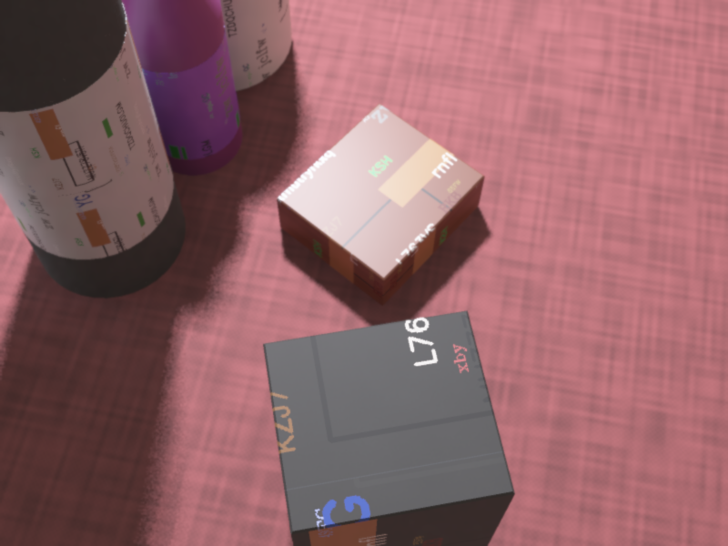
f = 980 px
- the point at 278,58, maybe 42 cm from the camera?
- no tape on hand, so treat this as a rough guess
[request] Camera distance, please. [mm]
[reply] 545 mm.
